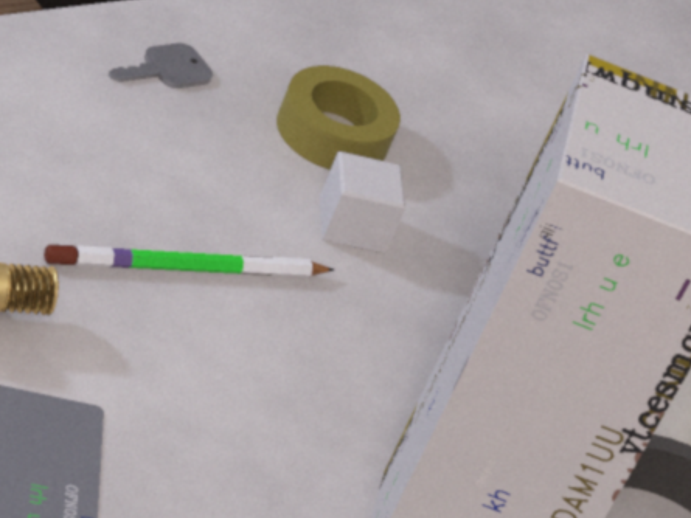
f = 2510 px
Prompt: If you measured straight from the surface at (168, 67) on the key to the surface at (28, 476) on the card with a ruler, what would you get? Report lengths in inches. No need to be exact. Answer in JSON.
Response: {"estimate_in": 11}

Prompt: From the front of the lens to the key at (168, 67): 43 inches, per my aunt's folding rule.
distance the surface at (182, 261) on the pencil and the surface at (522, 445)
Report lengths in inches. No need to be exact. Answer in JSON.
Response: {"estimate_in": 8}

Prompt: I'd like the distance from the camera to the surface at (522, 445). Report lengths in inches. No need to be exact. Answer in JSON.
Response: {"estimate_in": 33}

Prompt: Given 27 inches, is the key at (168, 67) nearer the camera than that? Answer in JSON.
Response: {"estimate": false}

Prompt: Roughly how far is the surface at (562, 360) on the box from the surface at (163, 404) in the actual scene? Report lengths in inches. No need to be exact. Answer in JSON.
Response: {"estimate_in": 8}

